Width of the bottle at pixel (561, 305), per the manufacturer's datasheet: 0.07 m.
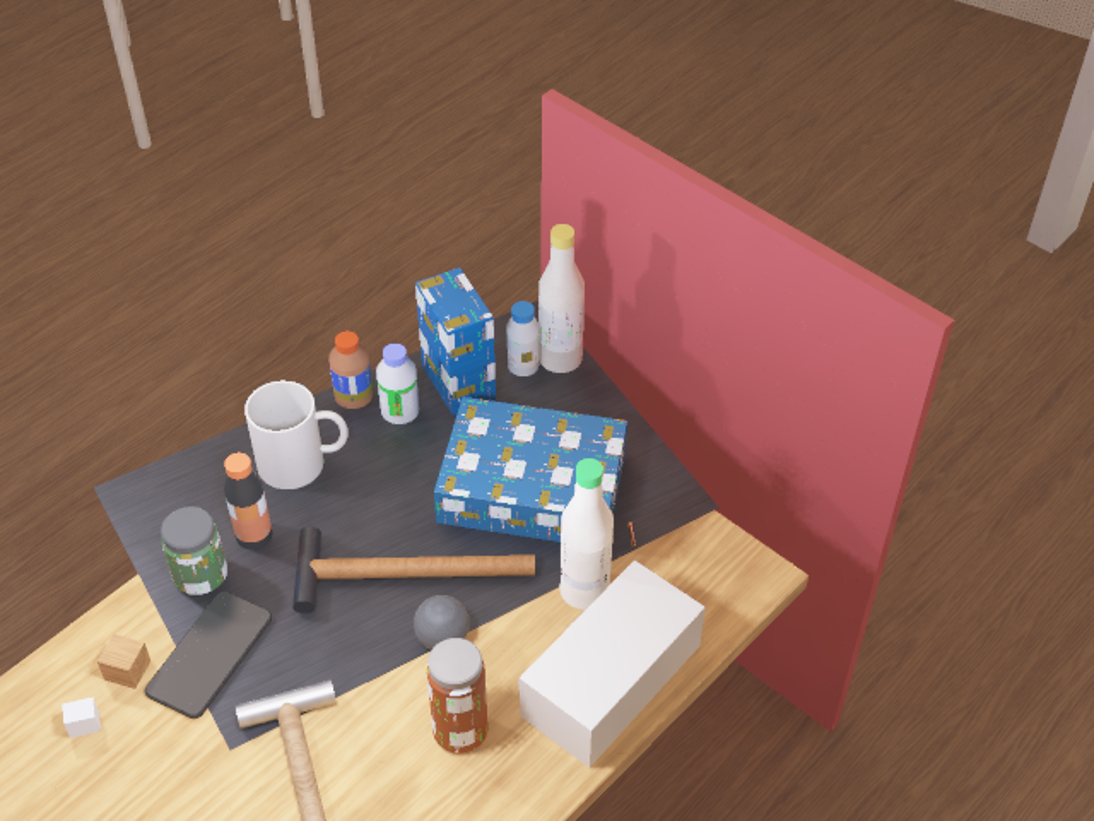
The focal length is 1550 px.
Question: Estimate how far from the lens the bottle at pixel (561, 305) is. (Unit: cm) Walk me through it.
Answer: True size = 7.0 cm, as given
Endpoints: (539, 298), (583, 298)
Size in the image = 583 - 539 = 44 px
Depth = focal length · true size / size in the image = 1550 · 7.0 / 44 = 246.6 cm
